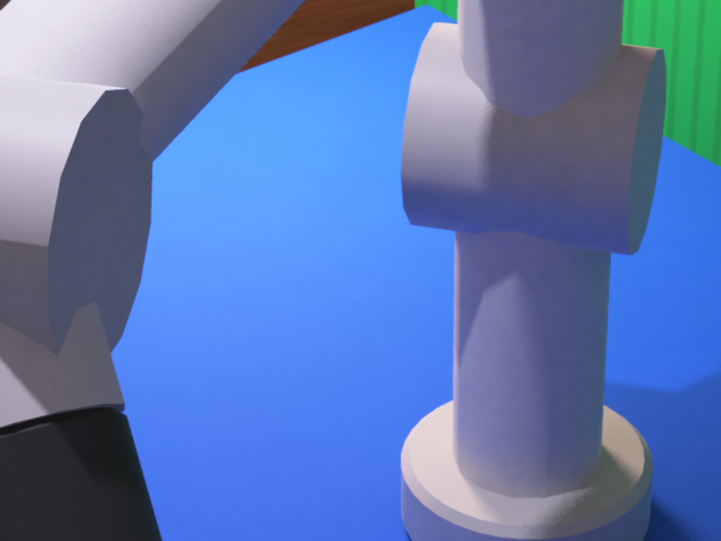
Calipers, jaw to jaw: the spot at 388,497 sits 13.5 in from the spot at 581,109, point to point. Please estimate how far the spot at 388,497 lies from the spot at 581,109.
13.5 in
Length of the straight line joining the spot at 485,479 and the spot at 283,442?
Approximately 7.1 in
